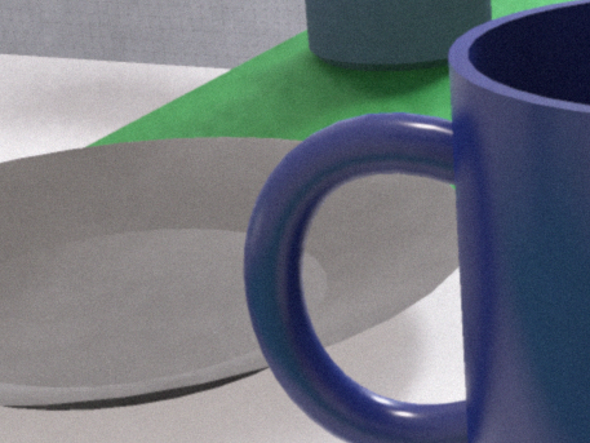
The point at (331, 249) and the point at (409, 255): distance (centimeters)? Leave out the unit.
3.4
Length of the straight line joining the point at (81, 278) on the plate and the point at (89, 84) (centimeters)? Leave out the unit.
316.1
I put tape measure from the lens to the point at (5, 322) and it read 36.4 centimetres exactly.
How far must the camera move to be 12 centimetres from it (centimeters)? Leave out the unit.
24.4
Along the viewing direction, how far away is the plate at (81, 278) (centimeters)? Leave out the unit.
38.7
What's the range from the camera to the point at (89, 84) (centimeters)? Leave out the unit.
350.6
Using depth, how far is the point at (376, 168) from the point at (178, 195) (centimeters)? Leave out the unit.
19.4
